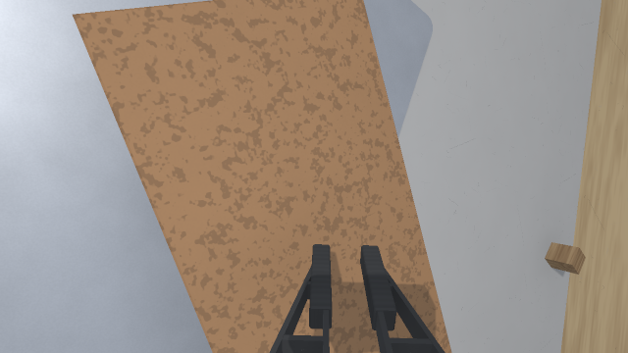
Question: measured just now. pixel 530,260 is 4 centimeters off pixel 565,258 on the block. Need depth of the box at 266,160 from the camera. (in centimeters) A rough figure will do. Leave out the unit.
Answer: 15

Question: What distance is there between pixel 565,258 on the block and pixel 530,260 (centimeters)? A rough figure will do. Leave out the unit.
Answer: 4

